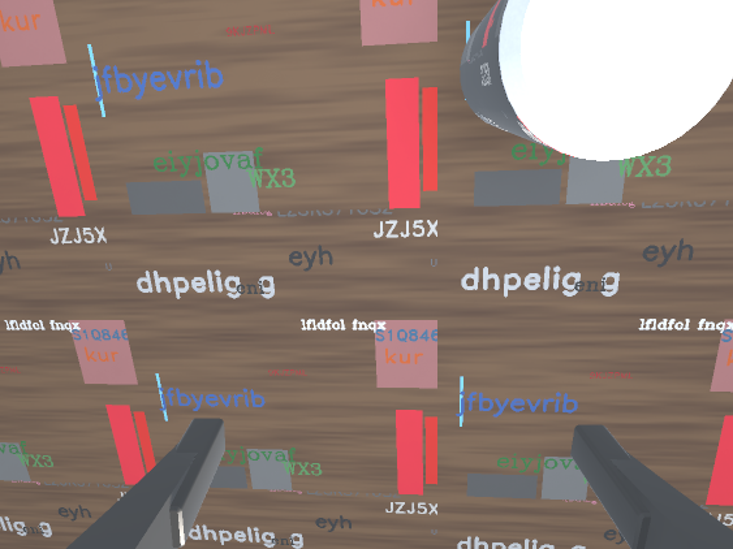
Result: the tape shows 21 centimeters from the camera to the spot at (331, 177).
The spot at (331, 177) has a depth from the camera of 21 centimeters.
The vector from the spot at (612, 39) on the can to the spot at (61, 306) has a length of 24.9 centimeters.
